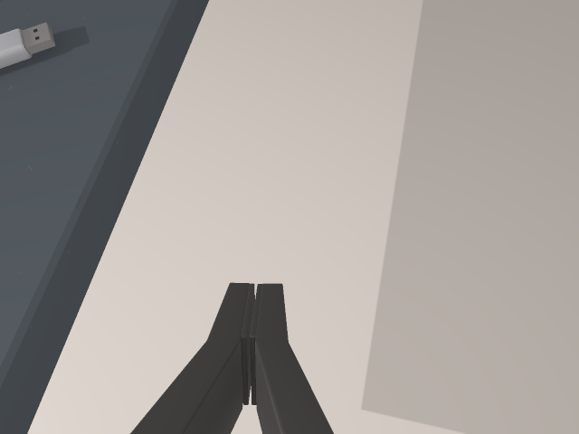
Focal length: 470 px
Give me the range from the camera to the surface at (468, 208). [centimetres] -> Approx. 84 centimeters.
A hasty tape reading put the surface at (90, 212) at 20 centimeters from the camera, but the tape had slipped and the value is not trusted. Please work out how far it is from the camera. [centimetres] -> Approx. 19.1 centimeters.
